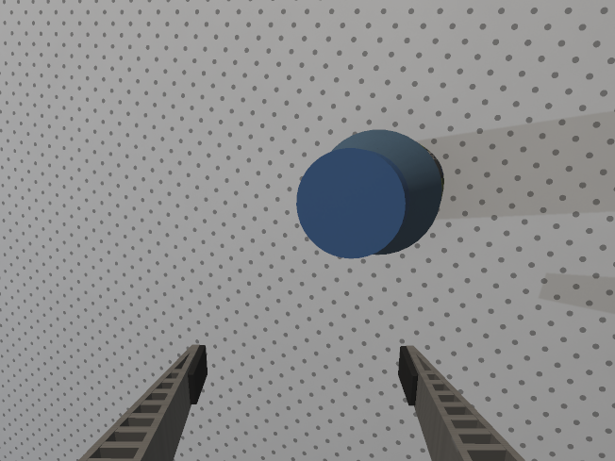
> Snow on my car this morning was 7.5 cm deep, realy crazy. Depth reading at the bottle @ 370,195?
11 cm, roughly.
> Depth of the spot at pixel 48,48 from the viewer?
The spot at pixel 48,48 sits about 32 cm away.
